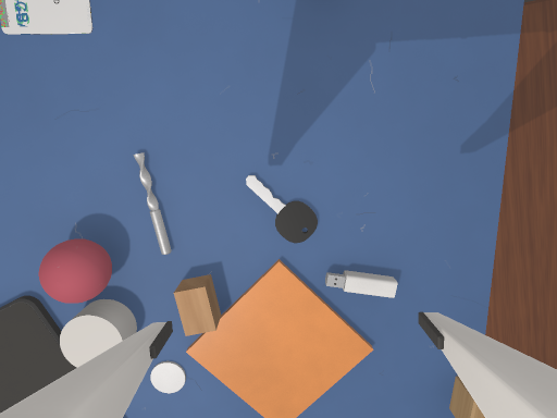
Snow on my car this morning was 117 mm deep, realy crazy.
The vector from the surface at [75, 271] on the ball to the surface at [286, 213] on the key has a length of 130 mm.
